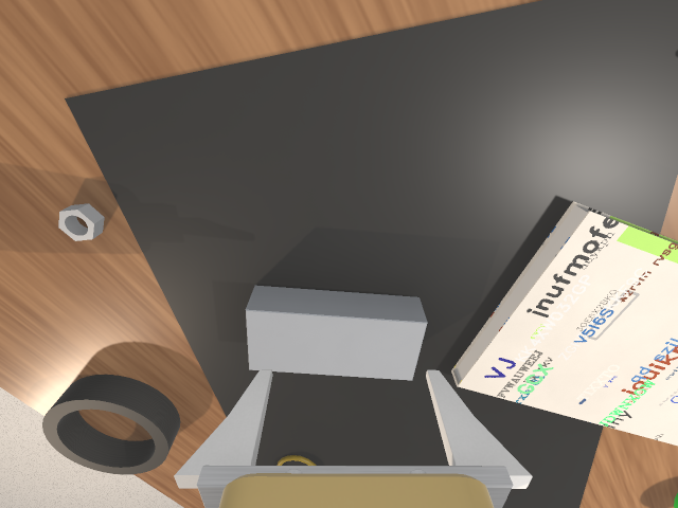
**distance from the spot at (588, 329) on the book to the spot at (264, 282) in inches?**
8.6 in

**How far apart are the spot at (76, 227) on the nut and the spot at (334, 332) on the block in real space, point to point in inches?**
6.7 in

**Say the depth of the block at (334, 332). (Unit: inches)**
8.6 in

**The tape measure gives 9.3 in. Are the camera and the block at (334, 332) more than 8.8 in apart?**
yep

